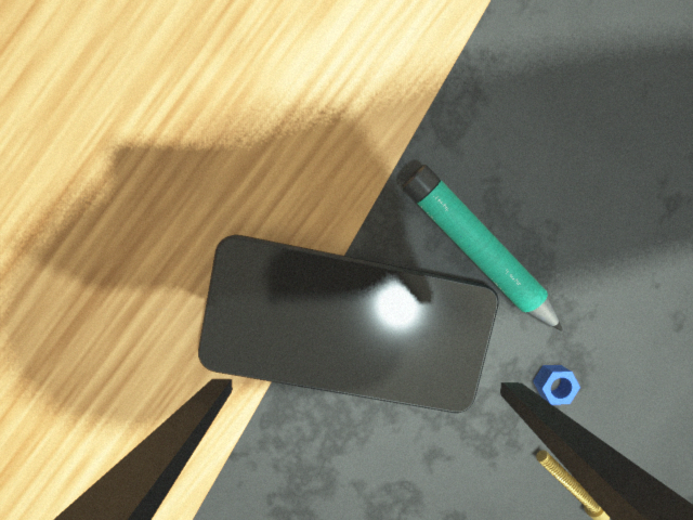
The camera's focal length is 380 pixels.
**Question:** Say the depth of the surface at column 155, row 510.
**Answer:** approx. 8.1 cm

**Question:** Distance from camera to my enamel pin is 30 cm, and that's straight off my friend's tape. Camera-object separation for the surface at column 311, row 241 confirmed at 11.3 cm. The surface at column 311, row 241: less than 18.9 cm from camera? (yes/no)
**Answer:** yes

